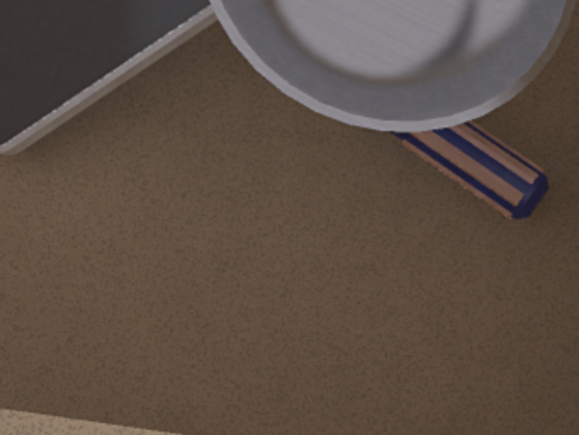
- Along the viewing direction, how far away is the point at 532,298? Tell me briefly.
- I'd say 418 millimeters.
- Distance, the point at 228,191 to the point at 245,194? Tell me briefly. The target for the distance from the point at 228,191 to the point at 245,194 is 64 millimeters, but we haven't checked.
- That's roughly 6 millimeters.
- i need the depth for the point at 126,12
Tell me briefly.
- Somewhere near 415 millimeters.
